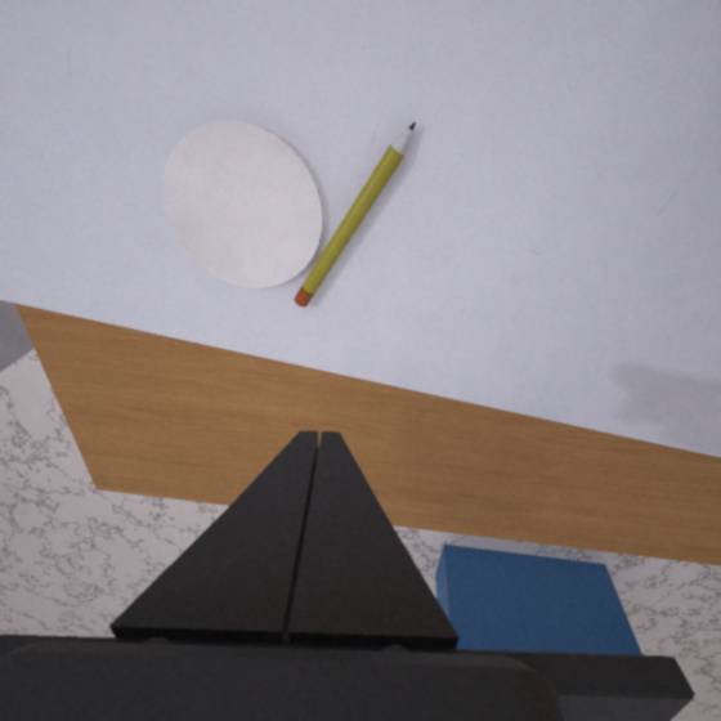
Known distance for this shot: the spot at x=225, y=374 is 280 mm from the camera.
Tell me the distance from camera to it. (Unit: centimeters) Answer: 28 cm
